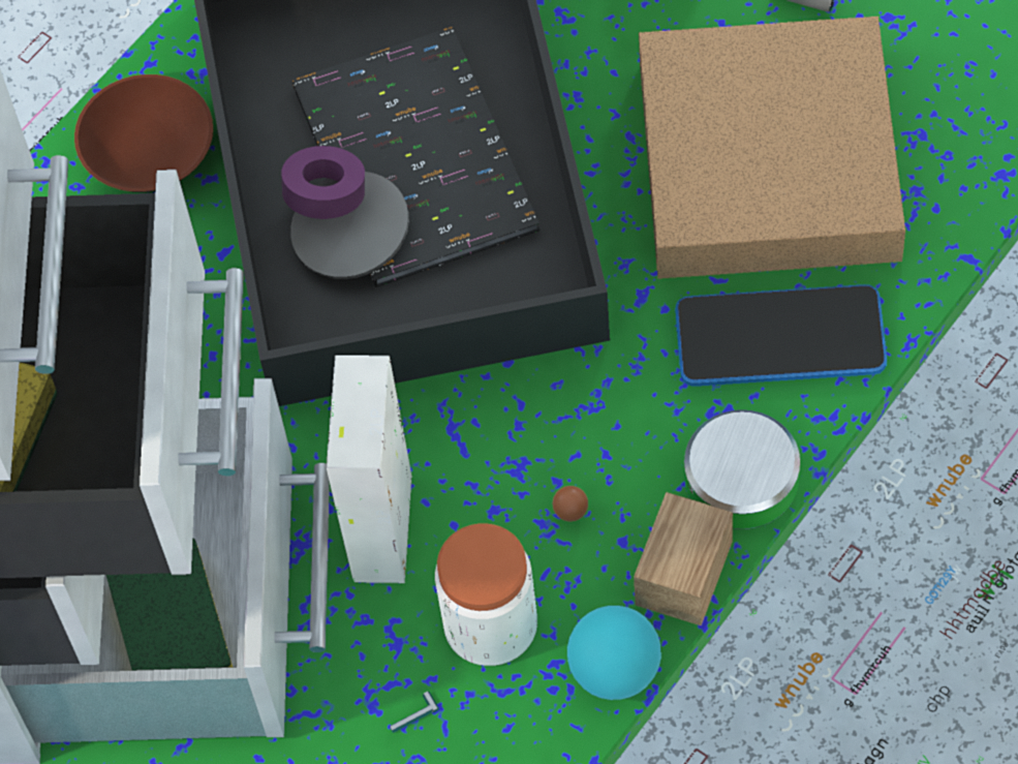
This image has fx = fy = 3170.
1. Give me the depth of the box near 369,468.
About 2.15 m
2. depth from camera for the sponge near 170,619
About 2.27 m
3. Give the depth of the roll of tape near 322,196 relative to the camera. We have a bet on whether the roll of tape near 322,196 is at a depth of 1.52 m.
About 2.41 m
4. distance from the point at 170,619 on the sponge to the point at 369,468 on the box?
About 0.22 m
